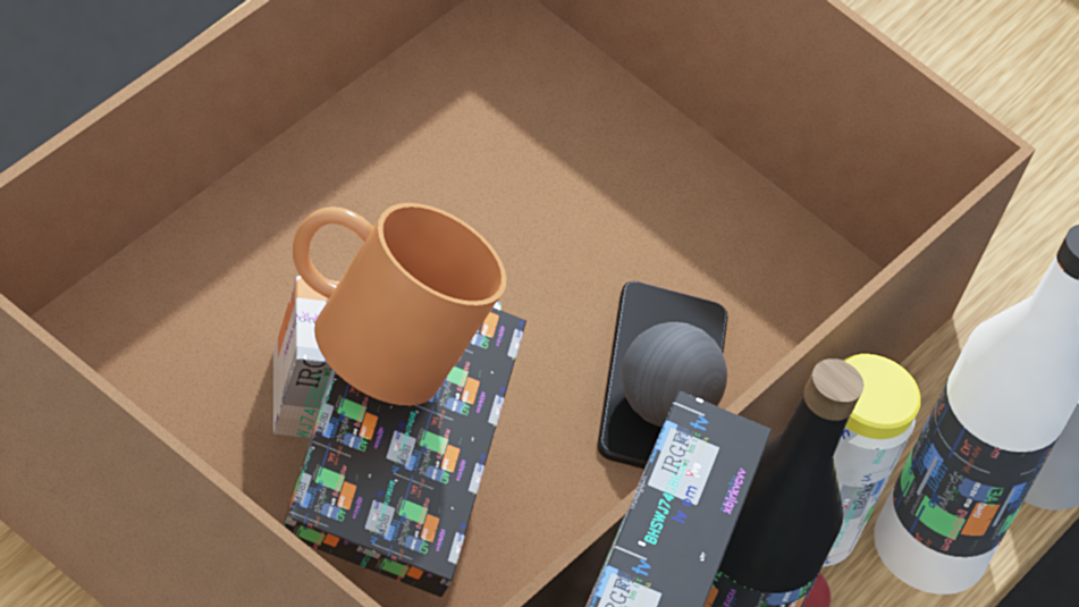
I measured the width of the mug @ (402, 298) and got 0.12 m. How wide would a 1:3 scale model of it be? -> It works out to 0.04 m.
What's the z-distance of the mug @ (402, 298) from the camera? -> The distance from the camera to the mug @ (402, 298) is 2.38 m.
